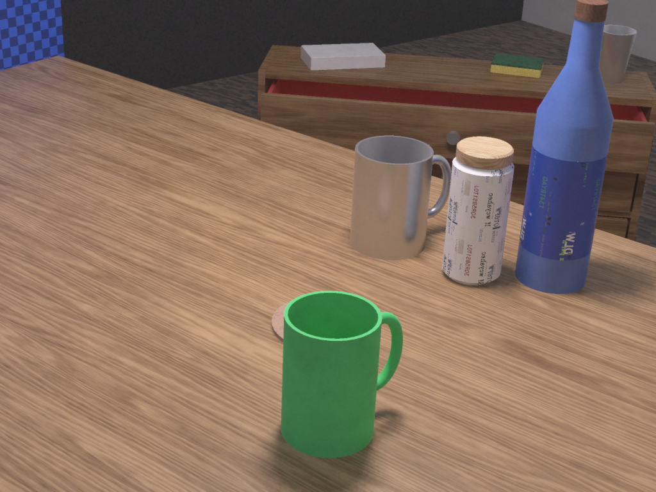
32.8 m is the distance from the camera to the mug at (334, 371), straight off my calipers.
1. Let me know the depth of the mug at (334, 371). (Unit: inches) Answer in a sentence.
32.8 m can't be right. It looks like about 32.8 in.
